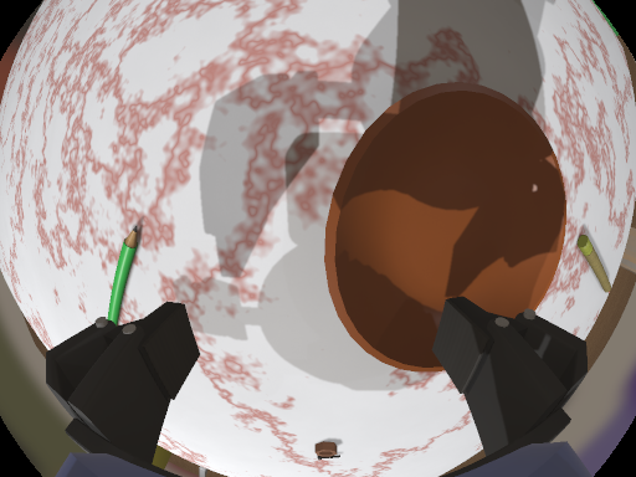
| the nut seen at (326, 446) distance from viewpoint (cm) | 12.3 |
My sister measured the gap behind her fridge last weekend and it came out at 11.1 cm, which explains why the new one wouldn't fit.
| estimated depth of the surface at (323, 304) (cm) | 9.4 |
